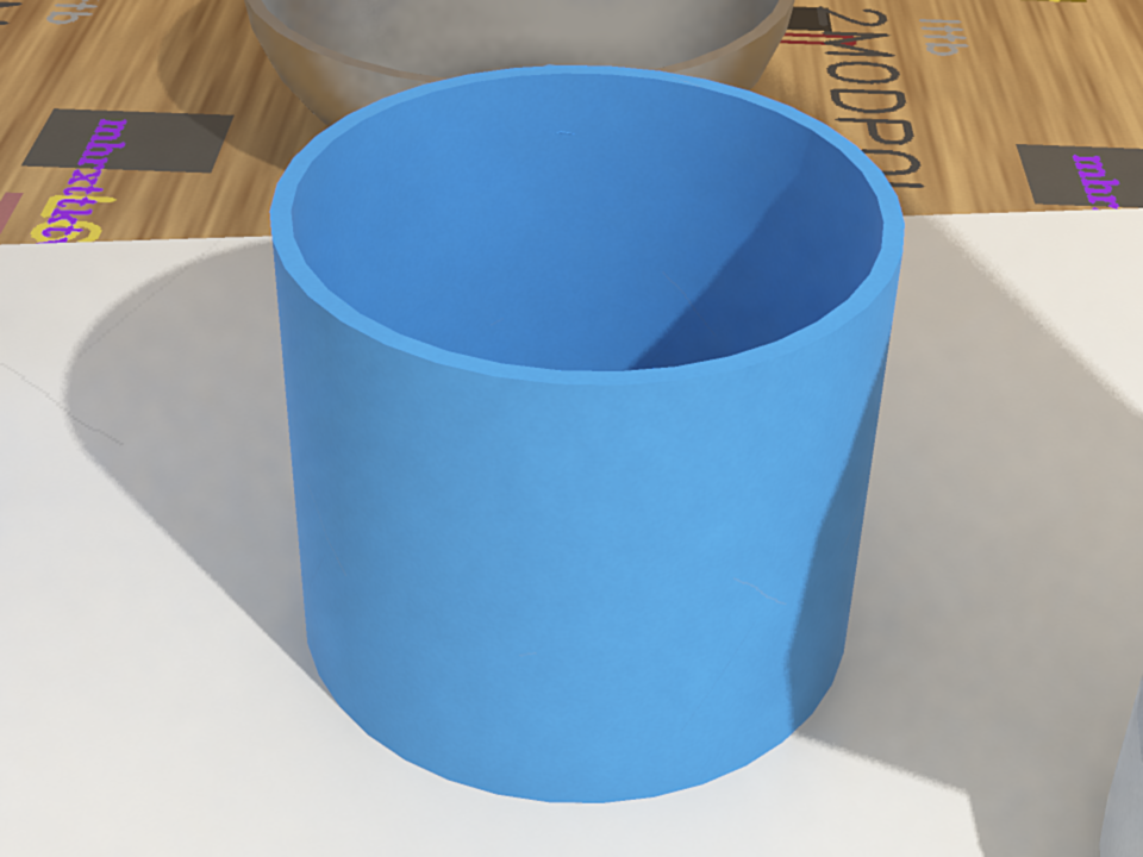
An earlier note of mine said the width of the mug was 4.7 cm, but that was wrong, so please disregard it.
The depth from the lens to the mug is 24.4 cm.
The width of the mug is 8.6 cm.
